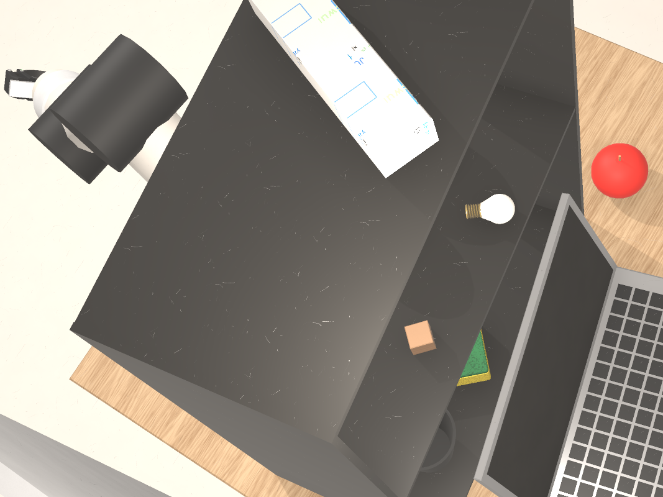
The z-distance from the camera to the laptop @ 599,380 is 129.6 cm.
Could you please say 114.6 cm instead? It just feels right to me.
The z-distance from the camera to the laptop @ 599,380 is 129.6 cm.
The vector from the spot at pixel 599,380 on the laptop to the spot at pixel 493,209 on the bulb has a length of 32.5 cm.
